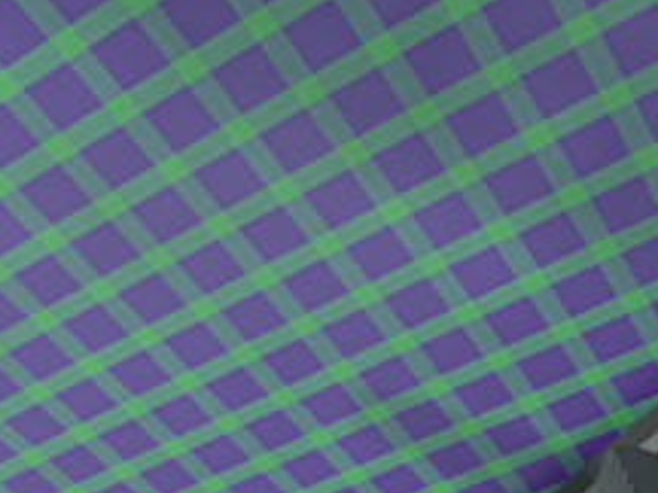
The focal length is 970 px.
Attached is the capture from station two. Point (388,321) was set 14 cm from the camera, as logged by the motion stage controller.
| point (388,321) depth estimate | 14 cm |
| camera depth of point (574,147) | 12 cm |
